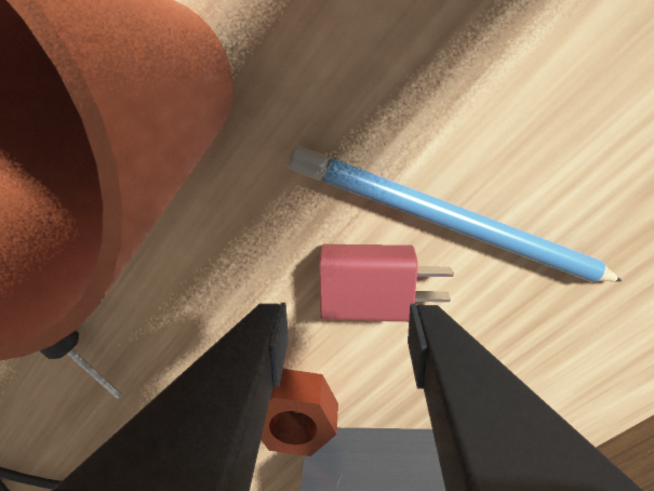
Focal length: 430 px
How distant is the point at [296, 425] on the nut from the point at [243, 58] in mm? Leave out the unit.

181

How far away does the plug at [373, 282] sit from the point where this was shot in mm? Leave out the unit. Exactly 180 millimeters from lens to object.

180

